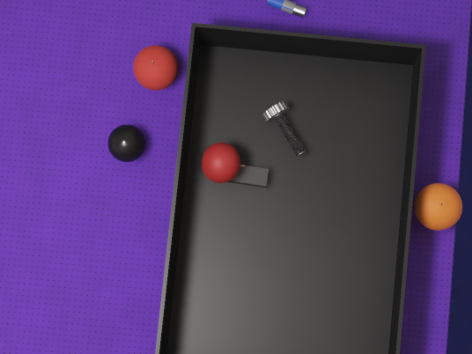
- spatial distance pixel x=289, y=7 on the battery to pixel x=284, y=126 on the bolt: 0.7 ft.
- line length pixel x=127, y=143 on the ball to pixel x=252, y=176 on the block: 0.7 ft.
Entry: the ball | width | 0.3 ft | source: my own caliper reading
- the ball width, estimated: 0.3 ft.
